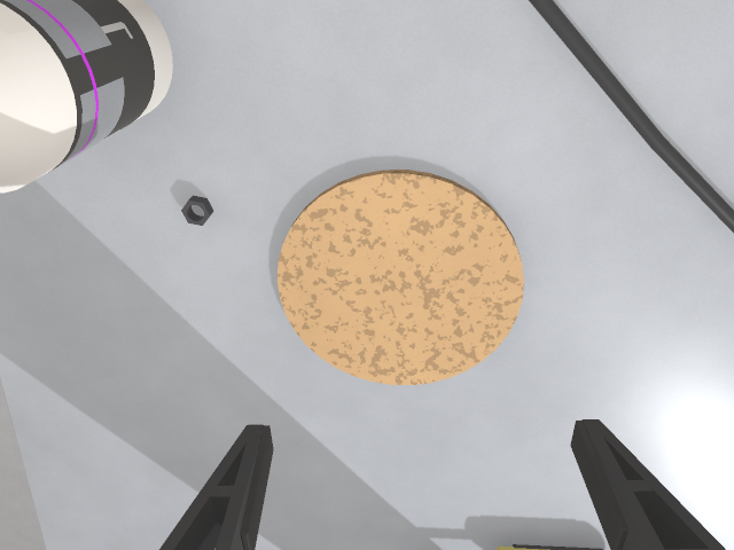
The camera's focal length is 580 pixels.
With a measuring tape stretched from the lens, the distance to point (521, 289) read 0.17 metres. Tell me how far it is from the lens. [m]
It's 0.17 metres, as stated.
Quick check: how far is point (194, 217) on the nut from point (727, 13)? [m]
Straight line: 0.145 metres.
